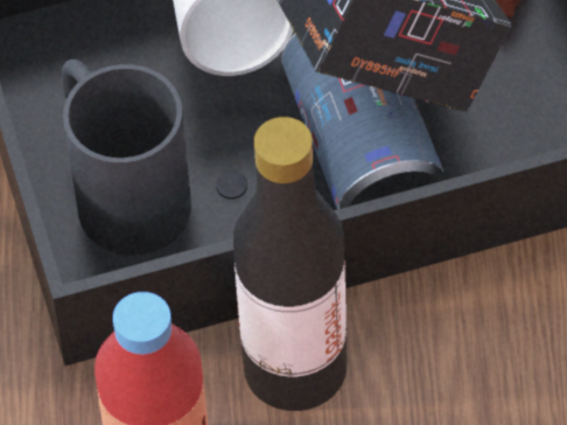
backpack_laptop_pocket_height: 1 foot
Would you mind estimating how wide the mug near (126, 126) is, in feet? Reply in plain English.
The physical width of the mug near (126, 126) comes out to 0.2 feet.
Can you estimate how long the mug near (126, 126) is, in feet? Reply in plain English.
The span of the mug near (126, 126) along its longest direction is 0.4 feet.
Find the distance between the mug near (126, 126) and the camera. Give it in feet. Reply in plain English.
The range from the camera to the mug near (126, 126) is 6.1 feet.
